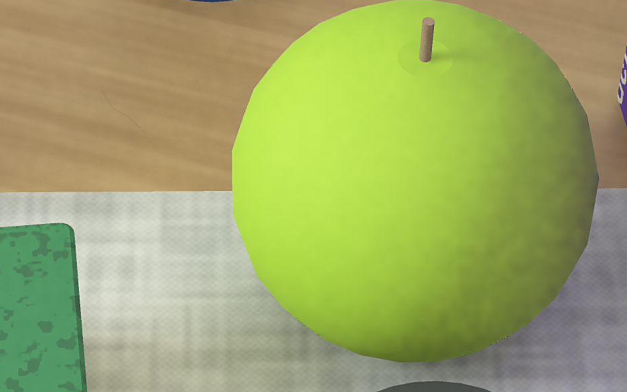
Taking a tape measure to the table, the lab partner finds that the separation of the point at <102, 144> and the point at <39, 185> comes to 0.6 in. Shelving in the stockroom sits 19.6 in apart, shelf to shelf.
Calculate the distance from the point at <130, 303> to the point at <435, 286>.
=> about 2.6 in
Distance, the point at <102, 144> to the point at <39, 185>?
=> 0.6 in
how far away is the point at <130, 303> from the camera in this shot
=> about 15 in
